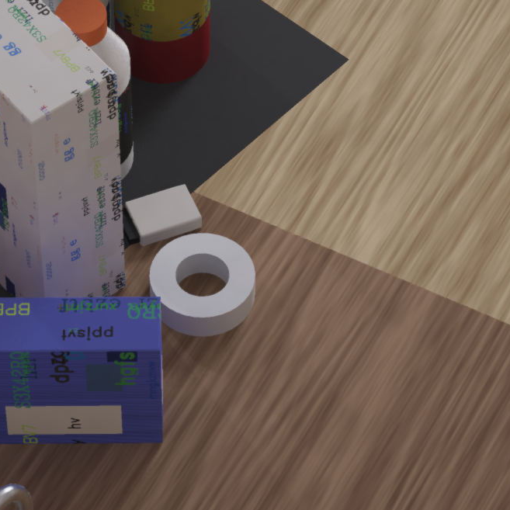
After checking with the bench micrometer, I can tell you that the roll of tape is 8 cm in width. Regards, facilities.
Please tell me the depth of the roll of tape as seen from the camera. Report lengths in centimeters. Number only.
232
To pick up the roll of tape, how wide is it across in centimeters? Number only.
8
